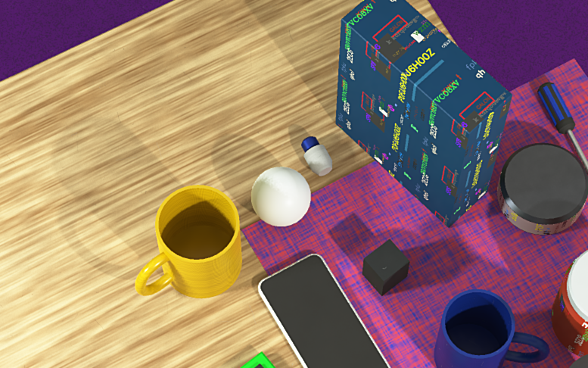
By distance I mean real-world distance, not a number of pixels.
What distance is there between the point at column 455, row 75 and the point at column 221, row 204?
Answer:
0.26 m
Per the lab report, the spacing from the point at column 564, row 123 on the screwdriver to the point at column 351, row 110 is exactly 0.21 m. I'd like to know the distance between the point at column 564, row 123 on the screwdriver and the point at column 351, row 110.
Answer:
0.21 m
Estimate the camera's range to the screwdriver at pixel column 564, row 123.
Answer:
1.68 m
